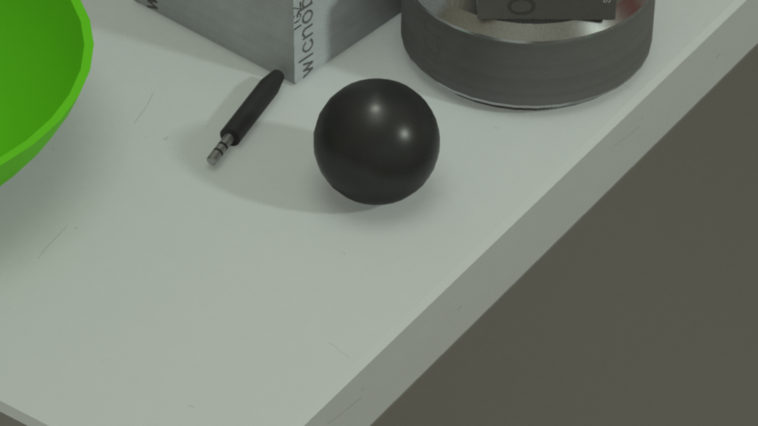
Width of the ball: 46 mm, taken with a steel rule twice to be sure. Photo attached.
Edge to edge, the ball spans 46 mm.
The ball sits 1019 mm from the camera.
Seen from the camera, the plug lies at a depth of 1081 mm.
